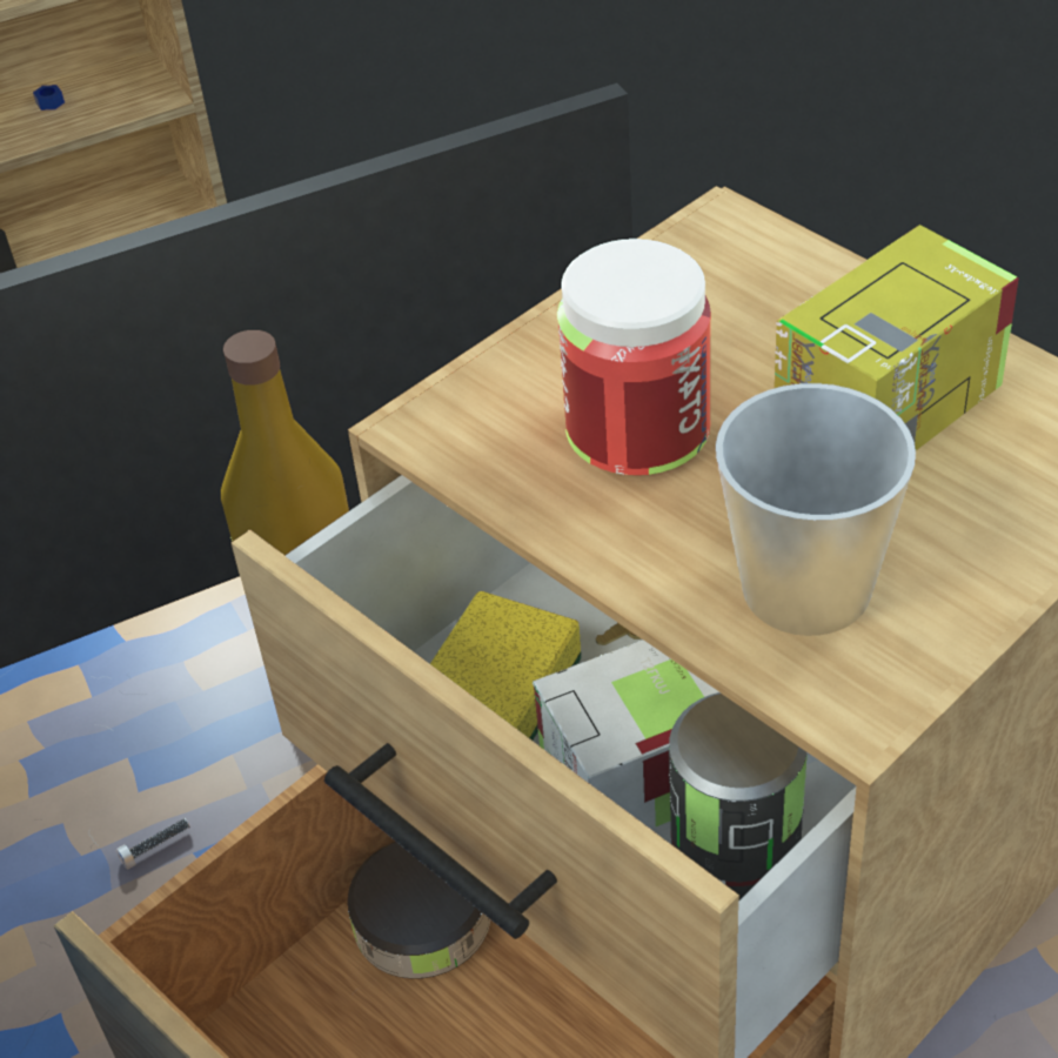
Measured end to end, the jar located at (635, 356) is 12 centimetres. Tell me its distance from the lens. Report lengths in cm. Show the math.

True size: about 12.0 cm, as given
Endpoints: (634, 239), (634, 474)
Size in pixels = 474 - 239 = 235 px
Focal length: about 1820 px
Depth = focal length * true size / size in pixels = 1820 * 12.0 / 235 = 92.9 cm
